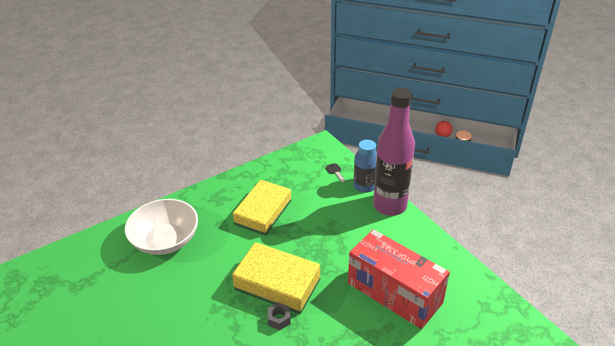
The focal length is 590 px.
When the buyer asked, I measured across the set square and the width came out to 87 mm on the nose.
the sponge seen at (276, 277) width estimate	80 mm
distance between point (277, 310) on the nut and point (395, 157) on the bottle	300 mm
